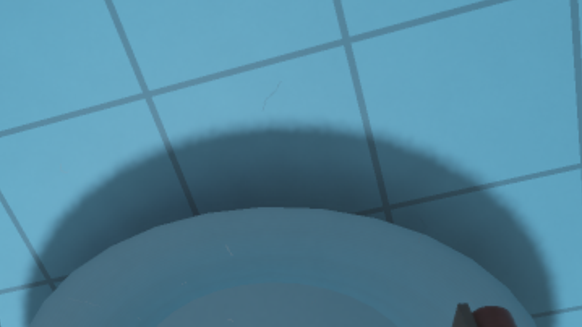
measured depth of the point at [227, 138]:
194 millimeters
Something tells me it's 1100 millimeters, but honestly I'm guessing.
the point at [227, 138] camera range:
194 millimeters
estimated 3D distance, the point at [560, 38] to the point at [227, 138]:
90 millimeters
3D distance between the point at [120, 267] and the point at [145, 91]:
54 millimeters
